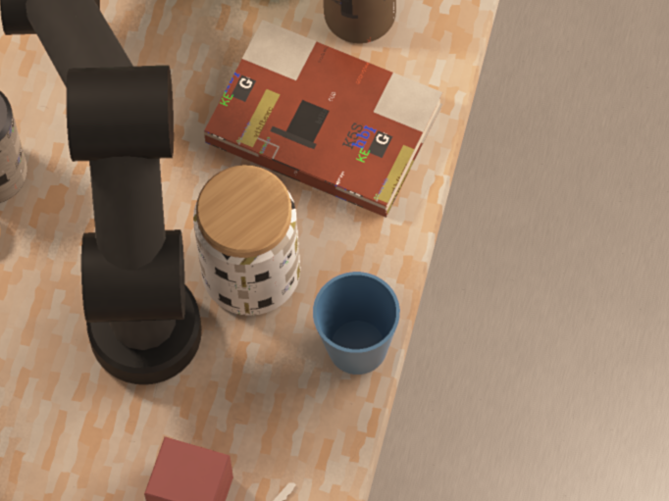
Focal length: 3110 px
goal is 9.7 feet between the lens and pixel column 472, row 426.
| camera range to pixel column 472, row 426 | 12 feet. |
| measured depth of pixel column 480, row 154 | 12.5 feet. |
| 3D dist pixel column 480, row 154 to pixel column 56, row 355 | 3.9 feet. |
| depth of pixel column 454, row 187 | 12.4 feet. |
